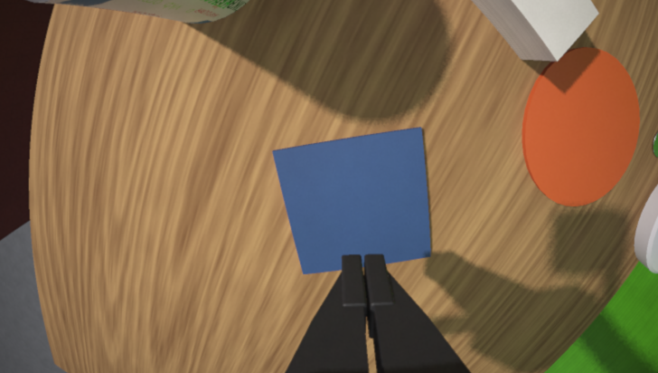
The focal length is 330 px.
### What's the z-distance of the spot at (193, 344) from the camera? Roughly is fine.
I'd say 24 cm.

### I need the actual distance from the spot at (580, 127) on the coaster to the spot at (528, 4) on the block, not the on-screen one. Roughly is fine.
Approximately 9 cm.

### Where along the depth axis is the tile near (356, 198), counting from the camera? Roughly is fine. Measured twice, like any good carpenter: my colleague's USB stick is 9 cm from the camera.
About 18 cm.

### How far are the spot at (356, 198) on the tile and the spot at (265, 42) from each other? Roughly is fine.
~10 cm

